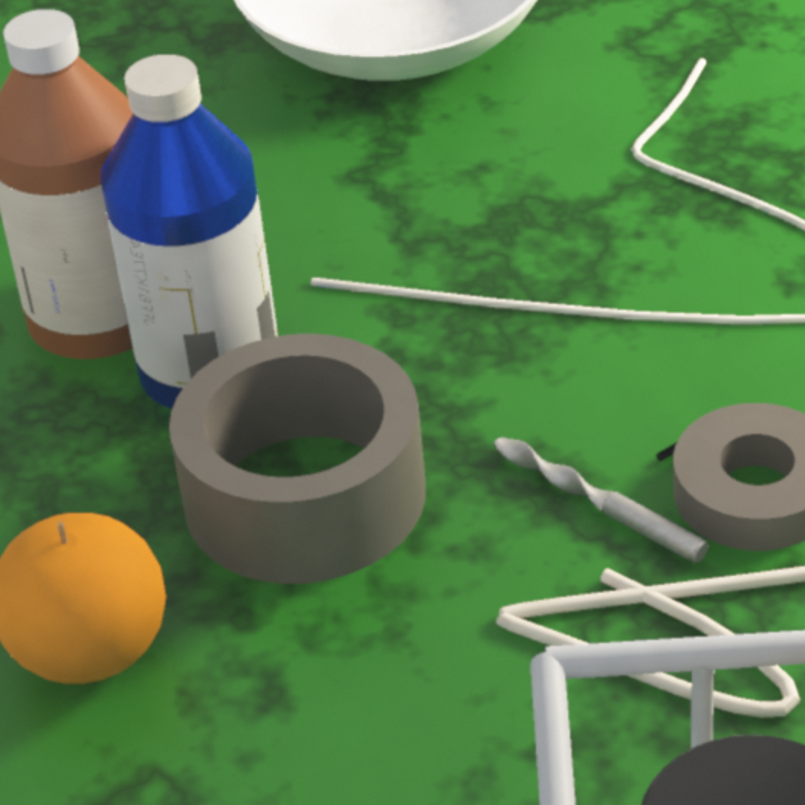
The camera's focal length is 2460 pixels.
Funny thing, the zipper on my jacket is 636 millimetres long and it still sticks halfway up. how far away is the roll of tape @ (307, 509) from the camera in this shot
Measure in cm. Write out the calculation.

Actual span ≈ 10.1 cm
Opposite edges: (179, 478), (420, 438)
Apparent span = sqrt((420 - 179)^2 + (478 - 438)^2) = 244 px
Distance from the camera = focal length * actual span / apparent span = 2460 * 10.1 / 244 = 101.8 cm
